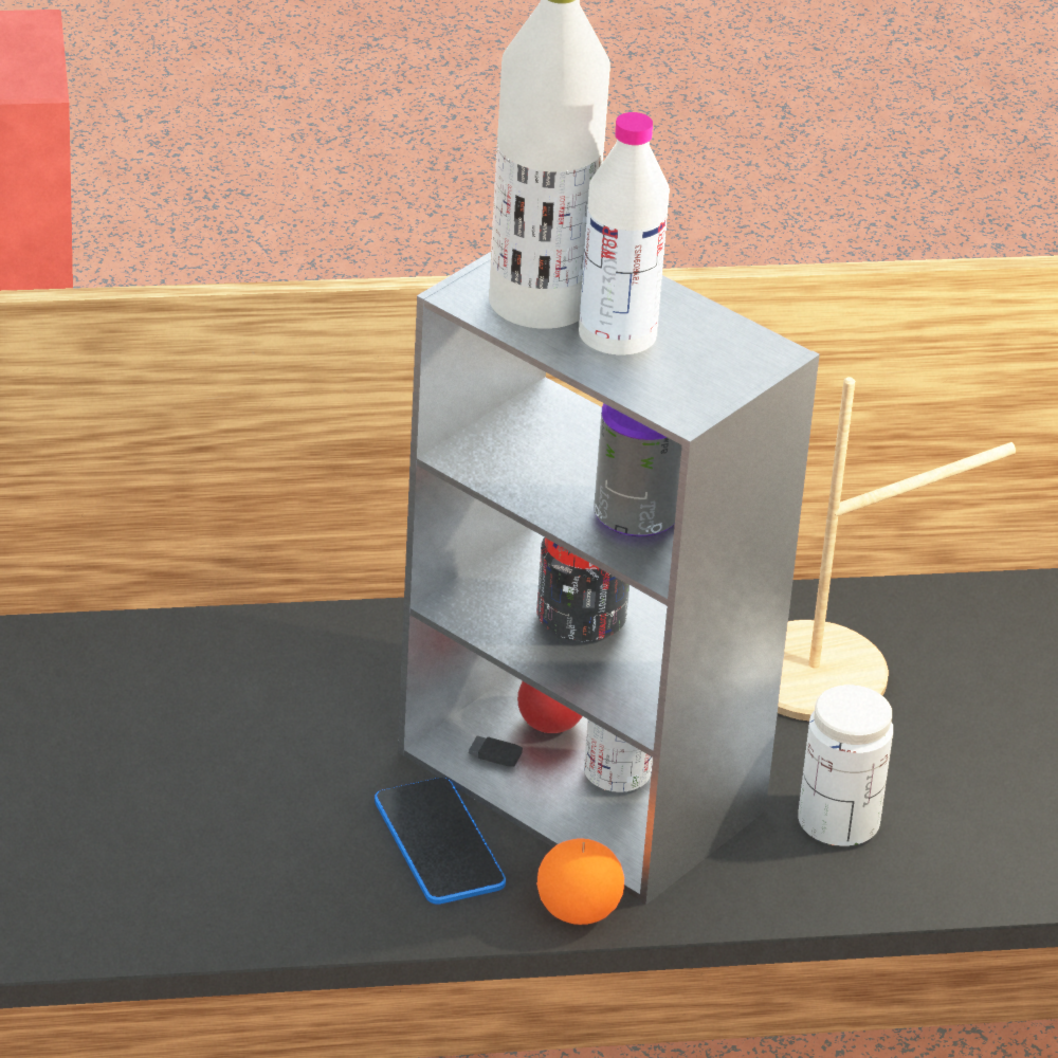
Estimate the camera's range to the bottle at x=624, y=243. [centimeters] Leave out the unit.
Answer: 324
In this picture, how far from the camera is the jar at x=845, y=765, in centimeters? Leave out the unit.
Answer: 353
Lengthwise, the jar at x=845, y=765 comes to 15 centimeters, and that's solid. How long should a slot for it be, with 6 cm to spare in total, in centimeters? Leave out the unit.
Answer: 21
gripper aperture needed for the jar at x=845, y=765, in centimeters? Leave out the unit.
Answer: 7
